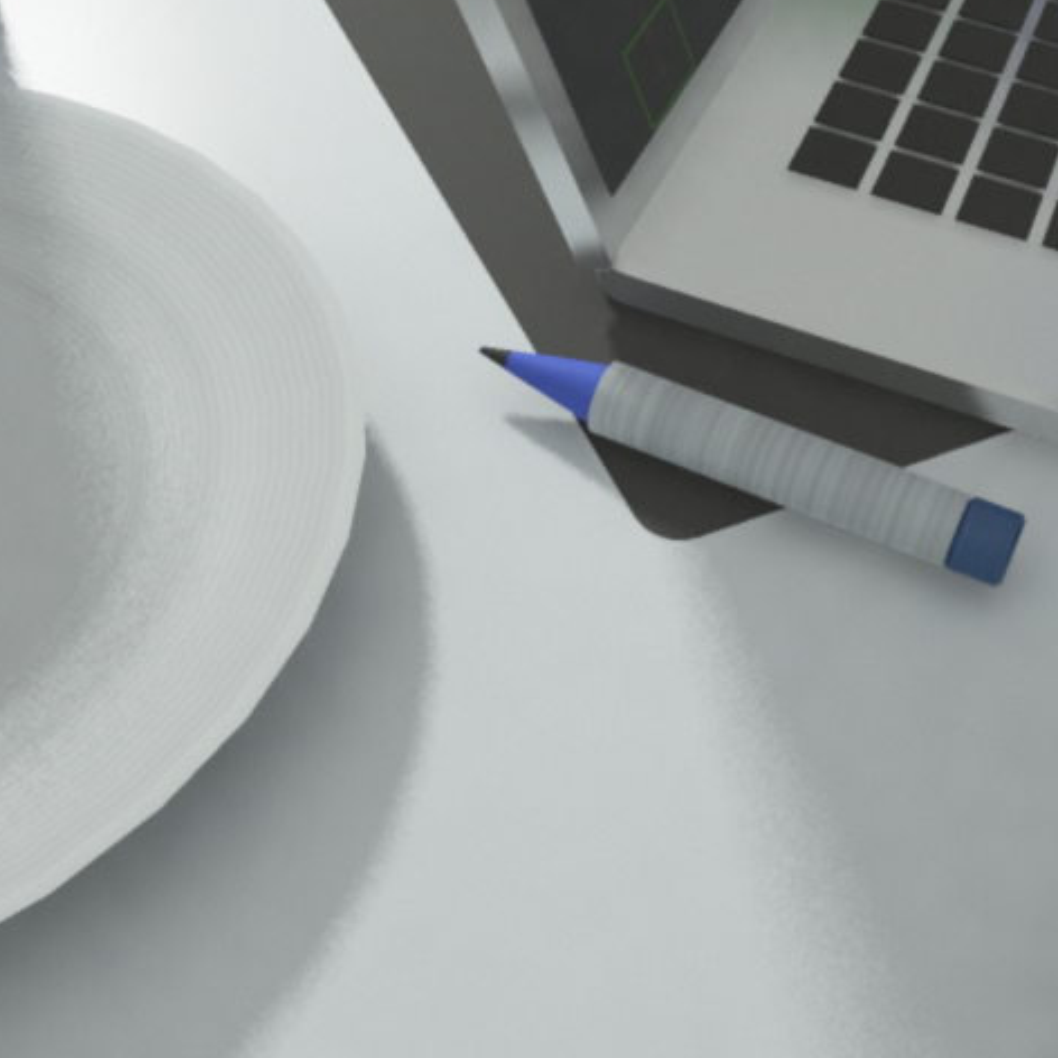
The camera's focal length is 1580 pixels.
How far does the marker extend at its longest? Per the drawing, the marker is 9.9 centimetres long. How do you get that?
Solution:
Physical span = 9.9 cm (from the question)
No estimate is needed, so the answer is 9.9 cm.
